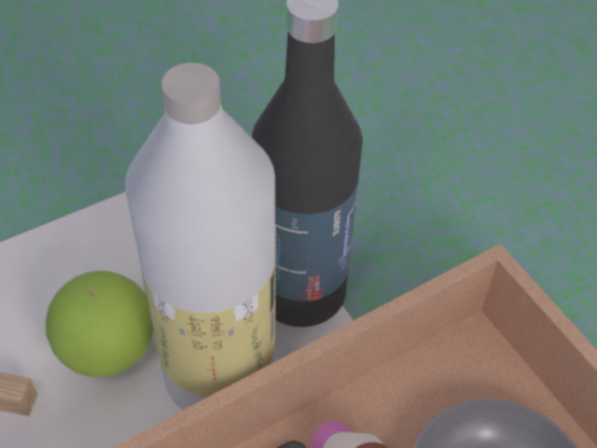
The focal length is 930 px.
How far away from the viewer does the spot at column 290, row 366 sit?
649 millimetres.
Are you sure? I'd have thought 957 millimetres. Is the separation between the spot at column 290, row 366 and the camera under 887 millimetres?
Yes.
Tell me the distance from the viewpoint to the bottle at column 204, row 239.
520 millimetres.
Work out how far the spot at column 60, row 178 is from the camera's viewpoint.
849 millimetres.
